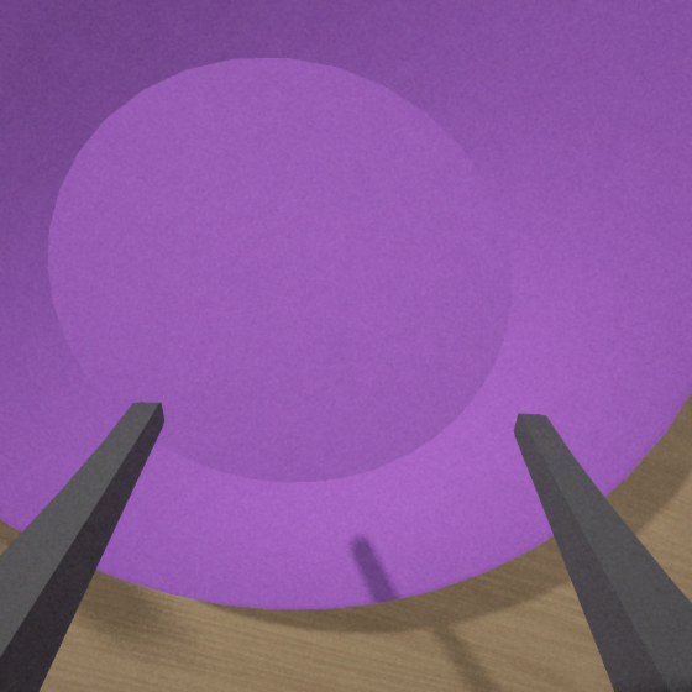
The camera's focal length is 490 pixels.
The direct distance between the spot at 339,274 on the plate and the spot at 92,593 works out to 193 mm.
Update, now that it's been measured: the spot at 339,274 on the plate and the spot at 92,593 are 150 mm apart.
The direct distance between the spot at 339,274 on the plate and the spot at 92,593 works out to 150 mm.
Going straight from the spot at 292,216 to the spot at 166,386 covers 55 mm.
